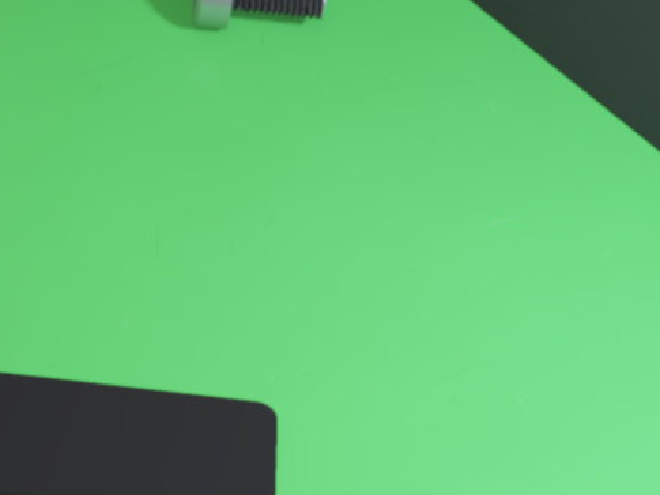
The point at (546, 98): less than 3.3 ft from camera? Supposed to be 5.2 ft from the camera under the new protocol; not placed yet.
No
